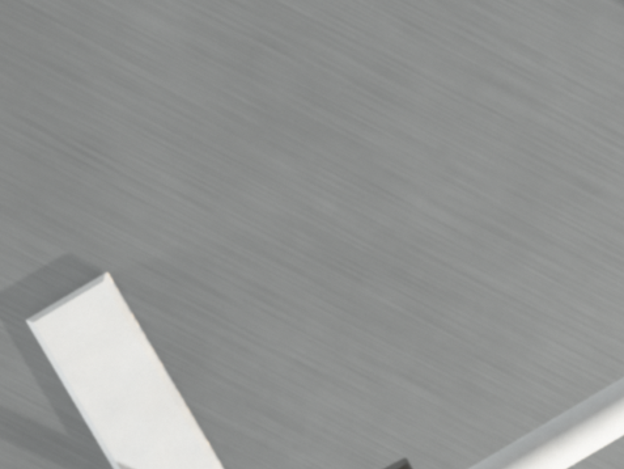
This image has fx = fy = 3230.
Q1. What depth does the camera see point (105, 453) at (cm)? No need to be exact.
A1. 104 cm.

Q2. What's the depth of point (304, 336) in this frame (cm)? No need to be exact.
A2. 105 cm.

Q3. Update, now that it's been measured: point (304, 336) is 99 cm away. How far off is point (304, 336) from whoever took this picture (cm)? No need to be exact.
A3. 99 cm.

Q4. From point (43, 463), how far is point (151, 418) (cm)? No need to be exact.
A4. 4 cm.

